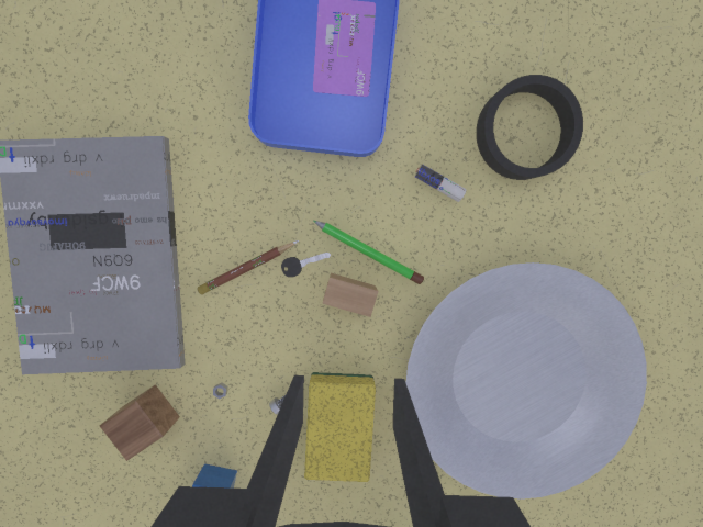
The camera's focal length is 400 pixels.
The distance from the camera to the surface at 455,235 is 15.8 inches.
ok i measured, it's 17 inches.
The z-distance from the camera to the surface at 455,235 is 17 inches.
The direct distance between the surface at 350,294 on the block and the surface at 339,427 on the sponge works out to 5.6 inches.
